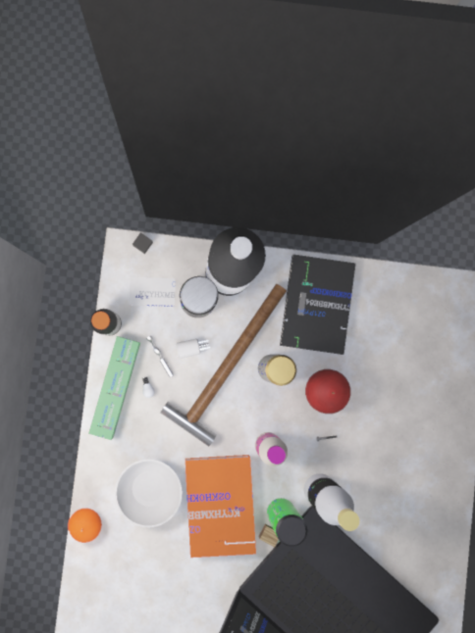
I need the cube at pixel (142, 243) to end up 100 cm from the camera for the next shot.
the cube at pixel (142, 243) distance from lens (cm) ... 124
